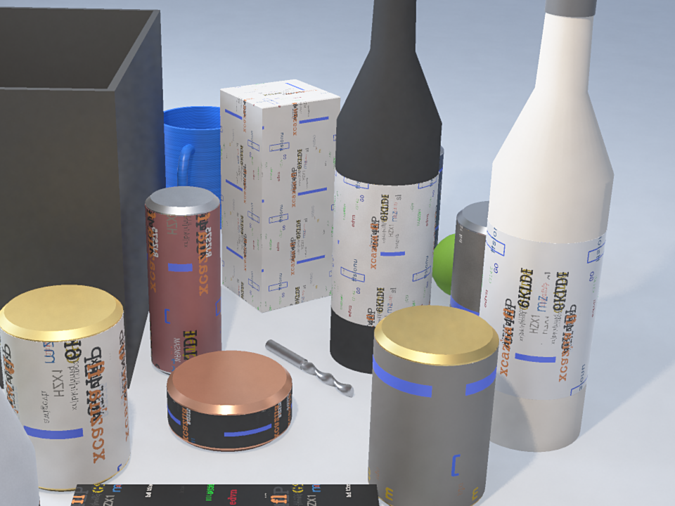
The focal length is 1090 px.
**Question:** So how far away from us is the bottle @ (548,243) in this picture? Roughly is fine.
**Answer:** Approx. 67 cm

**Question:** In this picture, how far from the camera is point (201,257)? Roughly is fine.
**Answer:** Approx. 77 cm

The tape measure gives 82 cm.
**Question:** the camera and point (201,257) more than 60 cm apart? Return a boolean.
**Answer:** True

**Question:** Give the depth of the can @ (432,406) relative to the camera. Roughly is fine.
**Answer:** Approx. 66 cm

